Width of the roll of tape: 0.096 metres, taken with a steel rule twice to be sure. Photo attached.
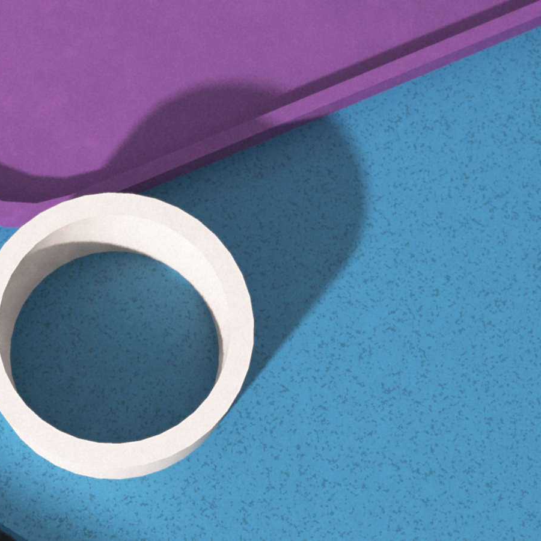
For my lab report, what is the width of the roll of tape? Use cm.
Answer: That's given as 9.6 cm.
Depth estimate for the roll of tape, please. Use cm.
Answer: The camera is 46.1 cm from the roll of tape.
